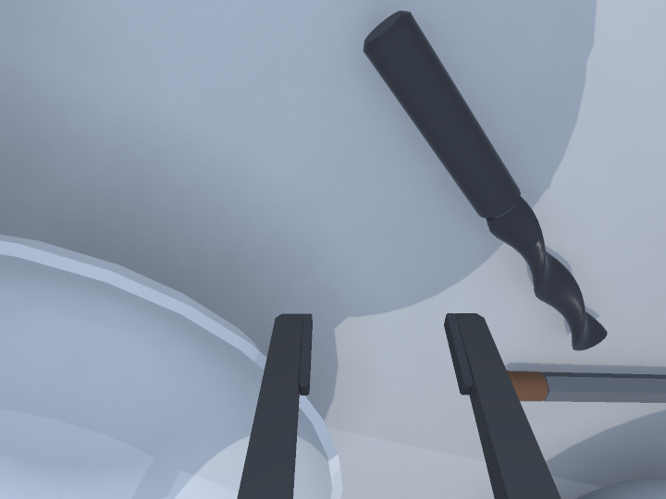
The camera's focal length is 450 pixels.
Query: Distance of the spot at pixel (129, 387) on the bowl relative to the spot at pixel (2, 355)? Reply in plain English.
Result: The segment joining the spot at pixel (129, 387) on the bowl and the spot at pixel (2, 355) has a length of 1.5 inches.
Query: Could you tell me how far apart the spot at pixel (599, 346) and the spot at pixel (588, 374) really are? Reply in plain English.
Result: The straight-line distance between the spot at pixel (599, 346) and the spot at pixel (588, 374) is 0.5 inches.
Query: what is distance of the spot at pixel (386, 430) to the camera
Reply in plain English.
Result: The spot at pixel (386, 430) is at a depth of 7.2 inches.
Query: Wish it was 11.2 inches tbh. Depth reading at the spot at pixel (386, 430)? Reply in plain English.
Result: The camera sees the spot at pixel (386, 430) at a depth of 7.2 inches.
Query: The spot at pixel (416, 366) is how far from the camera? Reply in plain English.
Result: The spot at pixel (416, 366) has a depth from the camera of 6.5 inches.
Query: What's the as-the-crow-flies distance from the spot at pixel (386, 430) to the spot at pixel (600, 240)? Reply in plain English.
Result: From the spot at pixel (386, 430) to the spot at pixel (600, 240) it is 4.2 inches.
